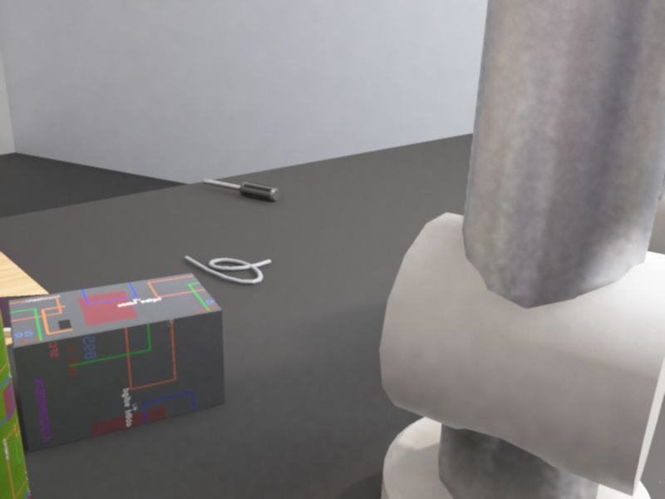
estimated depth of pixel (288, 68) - 3022mm
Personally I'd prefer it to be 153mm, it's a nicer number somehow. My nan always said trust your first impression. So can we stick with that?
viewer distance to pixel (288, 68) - 3022mm
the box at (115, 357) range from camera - 383mm
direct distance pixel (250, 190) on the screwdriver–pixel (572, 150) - 730mm
